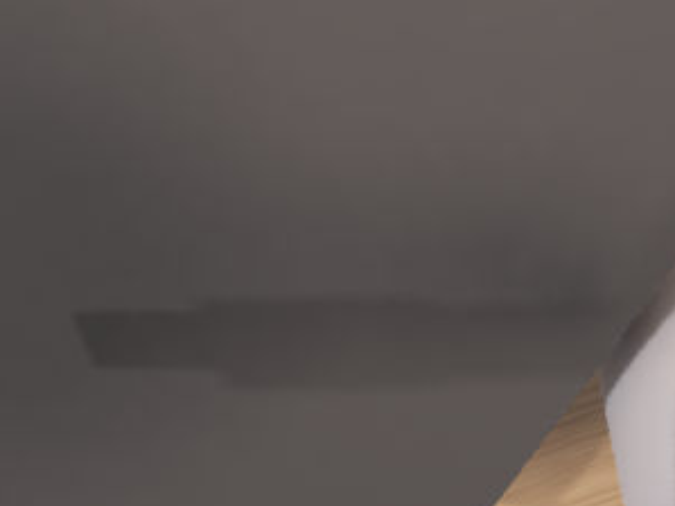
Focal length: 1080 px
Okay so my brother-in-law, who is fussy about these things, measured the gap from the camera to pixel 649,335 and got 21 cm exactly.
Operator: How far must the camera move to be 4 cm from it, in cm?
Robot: 17 cm
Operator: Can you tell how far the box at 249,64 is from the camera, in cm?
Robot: approximately 14.4 cm
